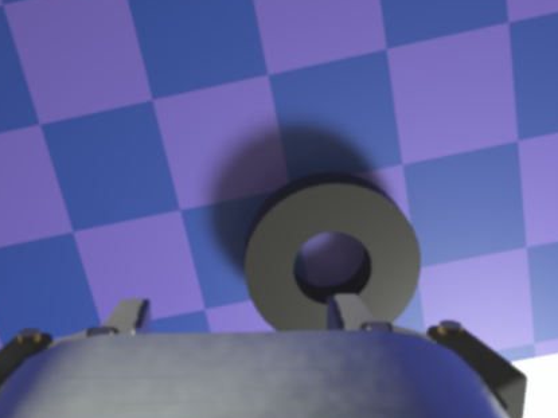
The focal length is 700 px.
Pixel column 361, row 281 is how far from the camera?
Approx. 296 mm
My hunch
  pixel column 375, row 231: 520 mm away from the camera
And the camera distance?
Approx. 281 mm
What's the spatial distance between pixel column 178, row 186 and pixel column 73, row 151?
Approx. 45 mm
